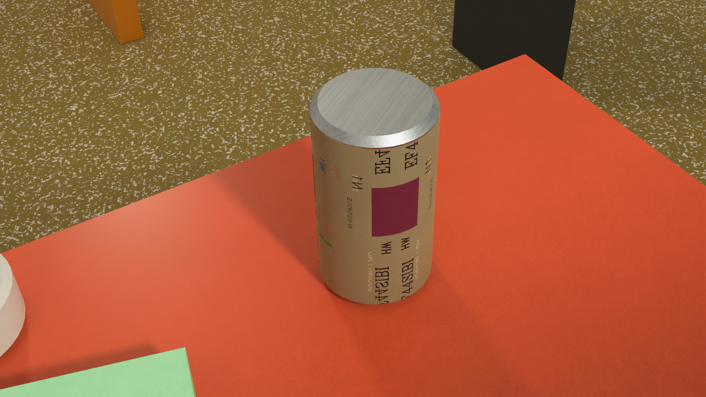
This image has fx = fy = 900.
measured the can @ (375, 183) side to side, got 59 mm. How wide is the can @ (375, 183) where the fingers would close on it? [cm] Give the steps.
Actual span: about 5.9 cm (as stated)
There's nothing to calculate: the width is 5.9 cm.
